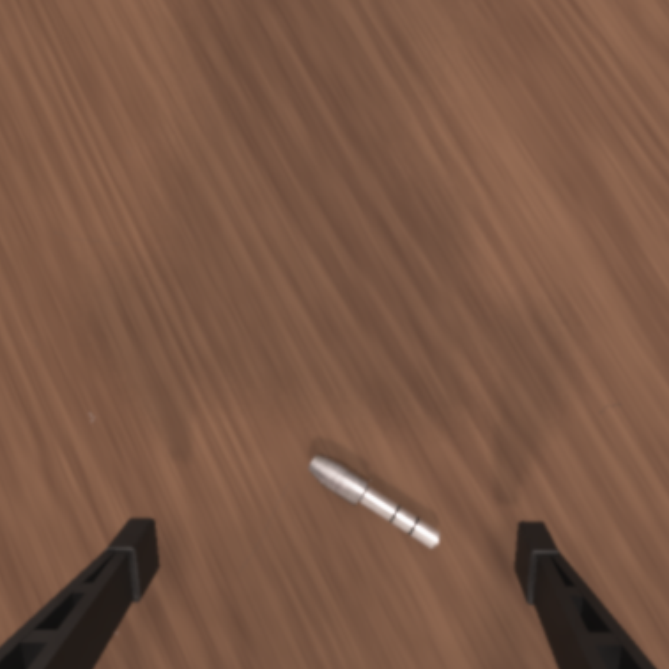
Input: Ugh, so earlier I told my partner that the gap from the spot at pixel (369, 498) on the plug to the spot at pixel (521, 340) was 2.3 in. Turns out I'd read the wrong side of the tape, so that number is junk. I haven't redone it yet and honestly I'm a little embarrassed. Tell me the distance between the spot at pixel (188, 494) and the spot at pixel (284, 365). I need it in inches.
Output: 2.3 in
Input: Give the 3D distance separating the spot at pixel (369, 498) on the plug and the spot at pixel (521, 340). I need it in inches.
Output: 3 in
